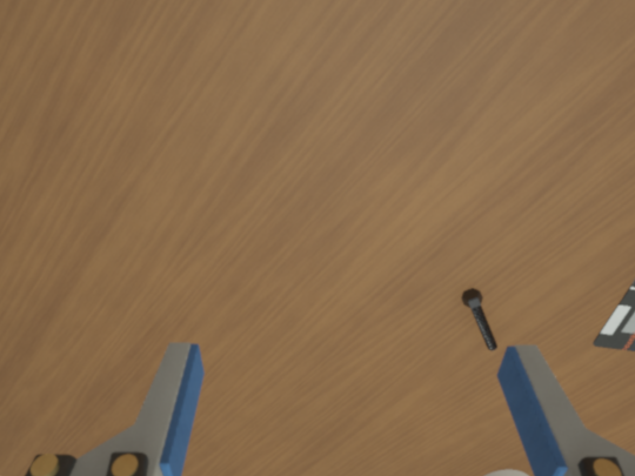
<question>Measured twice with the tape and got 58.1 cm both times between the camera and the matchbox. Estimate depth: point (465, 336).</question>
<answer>roughly 28.9 cm</answer>
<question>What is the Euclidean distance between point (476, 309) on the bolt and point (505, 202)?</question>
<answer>roughly 6.3 cm</answer>
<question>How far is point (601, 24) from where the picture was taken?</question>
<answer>roughly 19.9 cm</answer>
